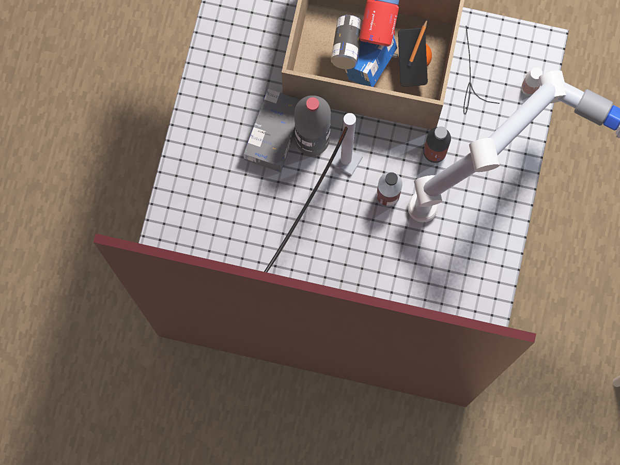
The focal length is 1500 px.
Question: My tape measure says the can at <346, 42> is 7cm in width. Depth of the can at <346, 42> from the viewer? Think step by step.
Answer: Actual size = 7.0 cm, as given
Edge pixels: (334, 39), (360, 44)
Size in pixels = √((360 - 334)² + (44 - 39)²) = 26 px
Depth = focal length · actual size / size in pixels = 1500 · 7.0 / 26 = 403.8 cm
